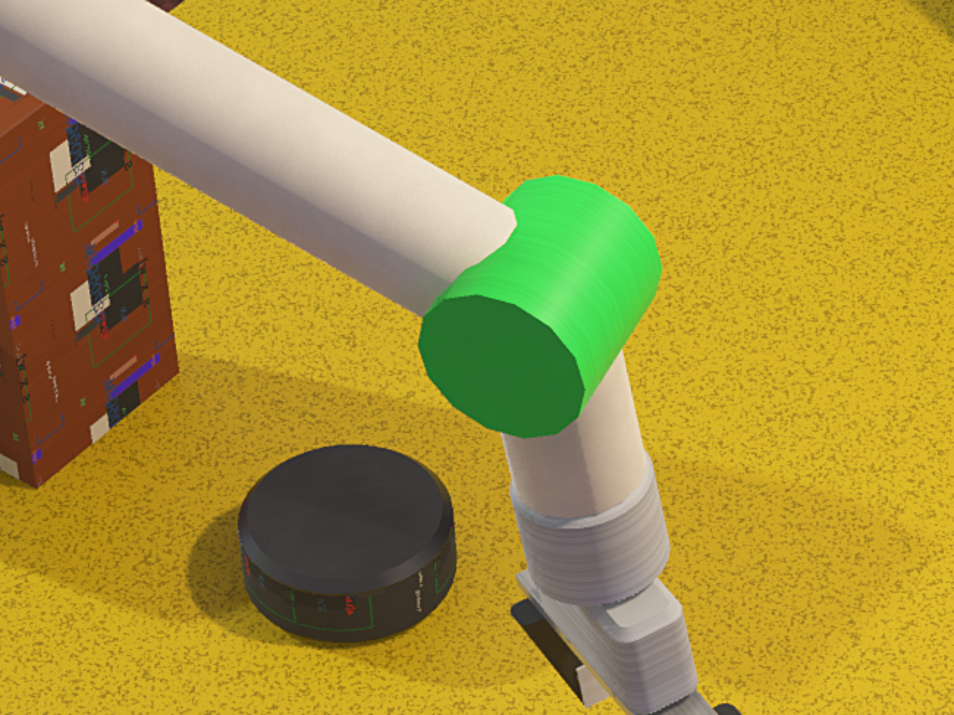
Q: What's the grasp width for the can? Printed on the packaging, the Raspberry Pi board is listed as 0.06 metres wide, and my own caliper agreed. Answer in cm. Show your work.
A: Distance ~ 169.3 cm
Edges: (241, 551), (454, 536)
Size in the image = sqrt((454 - 241)**2 + (551 - 536)**2) = 214 px
Focal length ~ 4330 px
True size = distance * size in the image / focal length = 169.3 * 214 / 4330 = 8.4 cm
